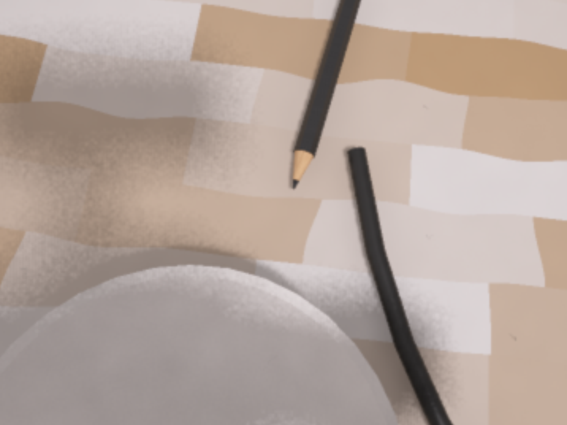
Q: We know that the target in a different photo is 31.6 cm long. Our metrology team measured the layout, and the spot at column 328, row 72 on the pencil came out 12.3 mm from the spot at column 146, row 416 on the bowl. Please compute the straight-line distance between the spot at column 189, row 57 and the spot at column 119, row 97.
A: Around 2.8 cm.
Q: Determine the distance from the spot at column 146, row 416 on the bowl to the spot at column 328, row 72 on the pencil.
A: About 12.3 cm, going by the photo. Is 12.3 mm a typo?
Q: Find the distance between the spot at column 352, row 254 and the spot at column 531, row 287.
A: Around 6 cm.
